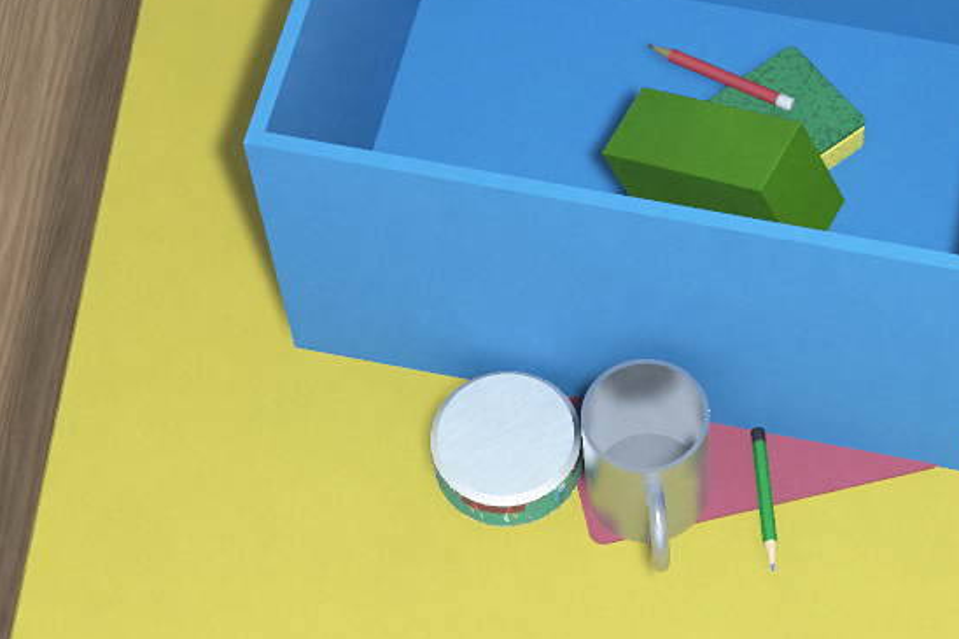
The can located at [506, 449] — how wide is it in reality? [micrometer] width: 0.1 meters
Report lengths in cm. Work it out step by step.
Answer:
Physical size = 10.0 cm (as stated)
No estimate is needed, so the answer is 10.0 cm.
